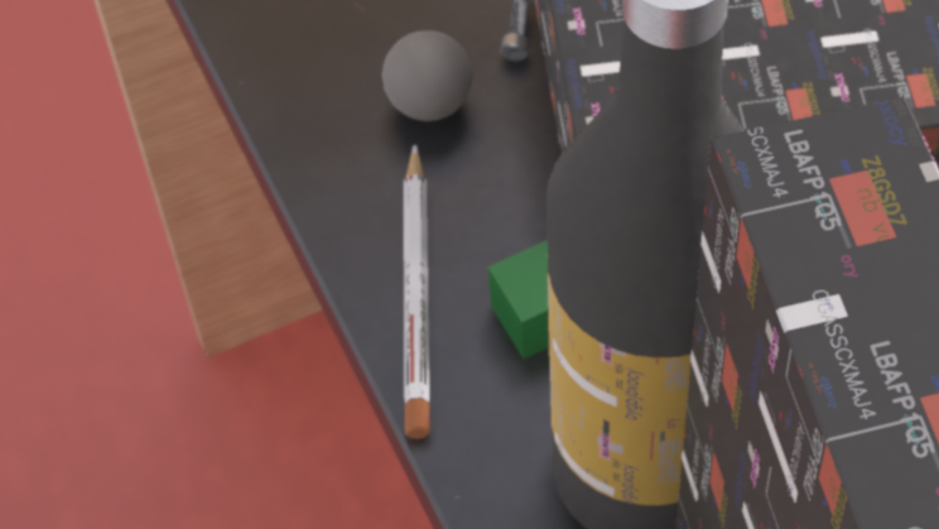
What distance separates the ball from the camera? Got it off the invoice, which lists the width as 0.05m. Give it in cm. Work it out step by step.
True span = 5.0 cm (your figure)
Edge pixels: (383, 75), (471, 75)
Span in the image = 471 − 383 = 88 px
Focal length ≈ 2000 px
Depth = focal length × true span ÷ span in the image = 2000 × 5.0 ÷ 88 = 113.6 cm
